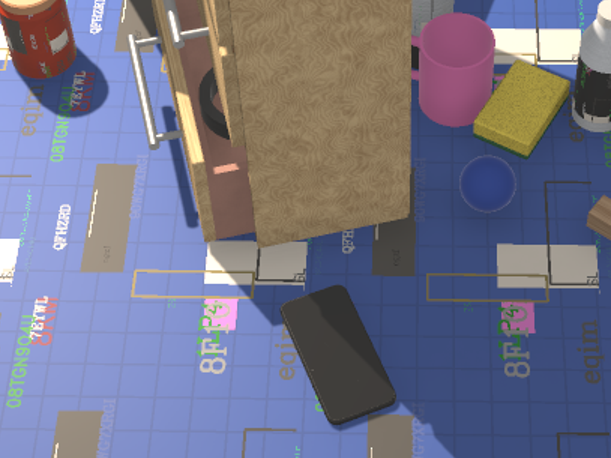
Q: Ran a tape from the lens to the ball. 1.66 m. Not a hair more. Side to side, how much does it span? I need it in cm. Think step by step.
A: Depth: about 166.0 cm (given)
Edges: (460, 183), (515, 183)
Apparent size = 515 - 460 = 55 px
Focal length: about 1660 px
Actual size = depth * apparent size / focal length = 166.0 * 55 / 1660 = 5.5 cm
